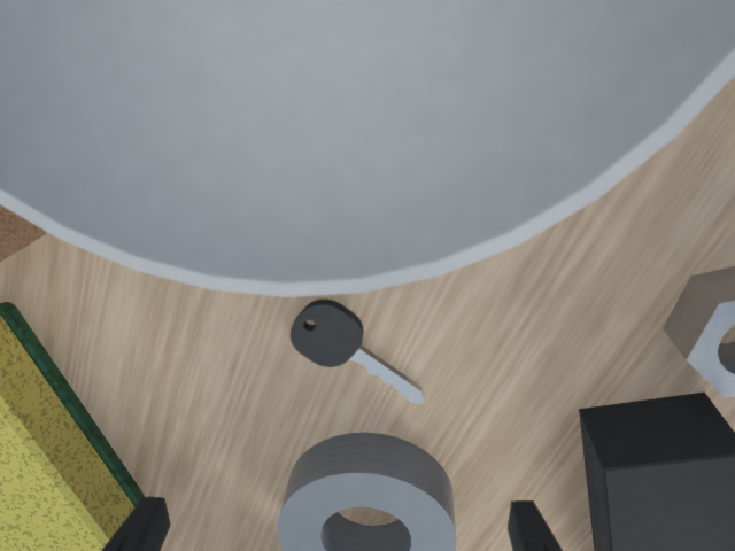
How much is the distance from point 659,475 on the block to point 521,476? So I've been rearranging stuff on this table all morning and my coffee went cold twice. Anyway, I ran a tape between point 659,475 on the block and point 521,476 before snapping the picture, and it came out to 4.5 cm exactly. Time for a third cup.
Straight line: 4.5 cm.

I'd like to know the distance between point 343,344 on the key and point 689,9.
Straight line: 10.7 cm.

